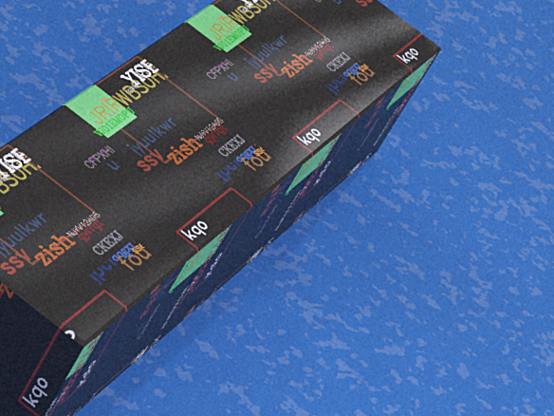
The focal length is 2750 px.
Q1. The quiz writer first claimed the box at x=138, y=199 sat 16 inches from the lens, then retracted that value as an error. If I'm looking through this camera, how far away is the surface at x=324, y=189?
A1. 29.4 inches.

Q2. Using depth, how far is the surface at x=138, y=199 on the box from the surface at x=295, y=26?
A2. 4.1 inches.

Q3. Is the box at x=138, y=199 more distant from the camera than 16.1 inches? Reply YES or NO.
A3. YES.

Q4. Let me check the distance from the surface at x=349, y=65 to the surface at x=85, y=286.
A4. 5.6 inches.

